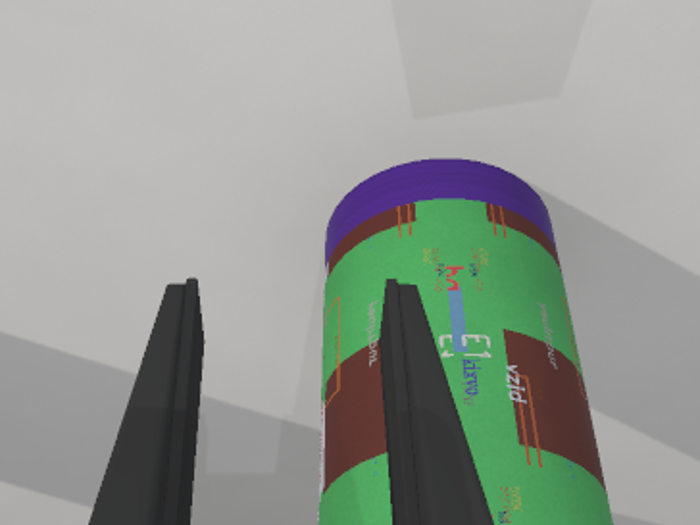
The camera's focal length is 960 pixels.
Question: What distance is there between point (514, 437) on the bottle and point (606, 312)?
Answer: 11.2 cm

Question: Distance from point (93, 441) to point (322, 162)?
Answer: 16.3 cm

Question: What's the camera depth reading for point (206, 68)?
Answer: 22.5 cm

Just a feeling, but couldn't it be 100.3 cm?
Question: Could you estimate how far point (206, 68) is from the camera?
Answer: 22.5 cm

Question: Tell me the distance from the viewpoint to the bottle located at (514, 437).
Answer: 19.3 cm

